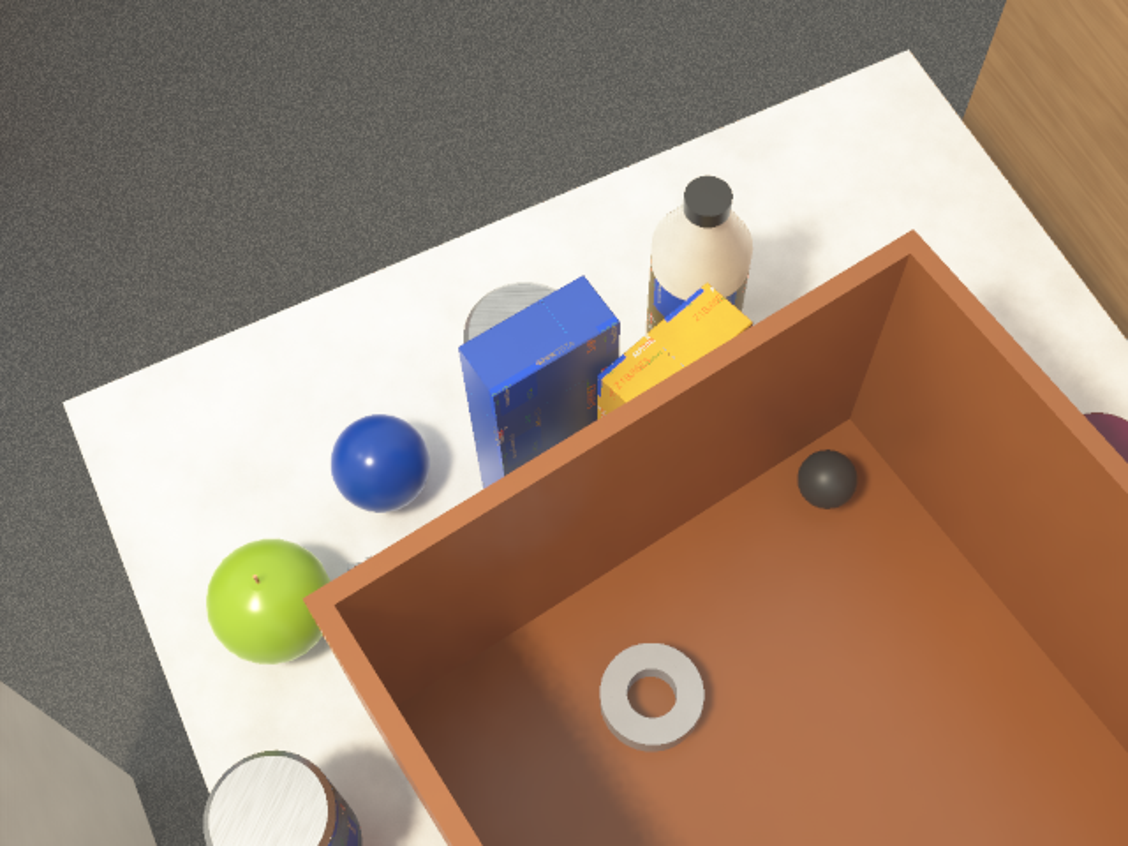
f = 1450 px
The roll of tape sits 91cm from the camera.
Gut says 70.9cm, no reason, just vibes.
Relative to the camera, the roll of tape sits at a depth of 91cm.
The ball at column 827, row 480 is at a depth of 95.9cm.
